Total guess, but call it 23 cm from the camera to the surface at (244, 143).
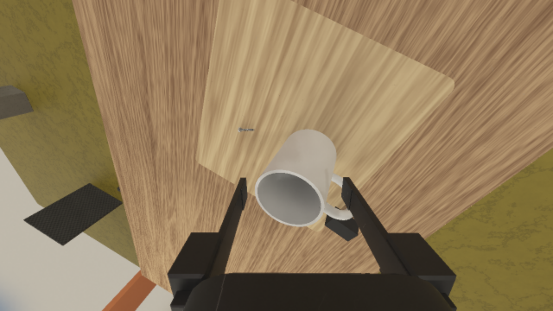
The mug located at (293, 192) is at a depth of 25.5 cm.
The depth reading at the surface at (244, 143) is 30.4 cm.
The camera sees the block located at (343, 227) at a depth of 28.4 cm.
